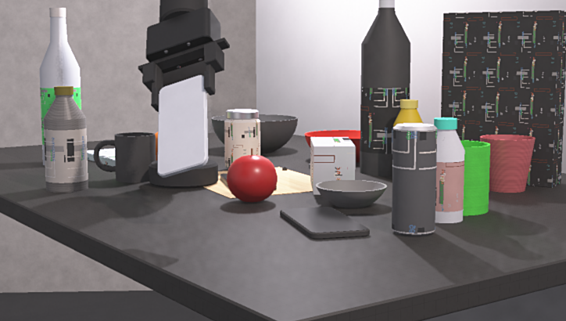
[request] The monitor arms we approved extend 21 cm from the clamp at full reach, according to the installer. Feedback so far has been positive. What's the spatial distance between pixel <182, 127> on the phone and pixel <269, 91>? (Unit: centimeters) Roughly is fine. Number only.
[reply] 122
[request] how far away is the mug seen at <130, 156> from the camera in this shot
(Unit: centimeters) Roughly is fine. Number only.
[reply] 144
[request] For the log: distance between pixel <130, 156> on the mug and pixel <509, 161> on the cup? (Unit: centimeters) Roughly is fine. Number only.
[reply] 62
